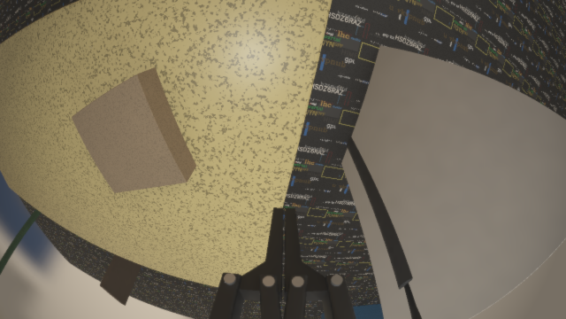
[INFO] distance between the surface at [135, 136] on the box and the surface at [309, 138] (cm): 80.4
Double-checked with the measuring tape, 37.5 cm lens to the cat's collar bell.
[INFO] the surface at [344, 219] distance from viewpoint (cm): 121.4
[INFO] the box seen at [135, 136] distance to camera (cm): 16.8
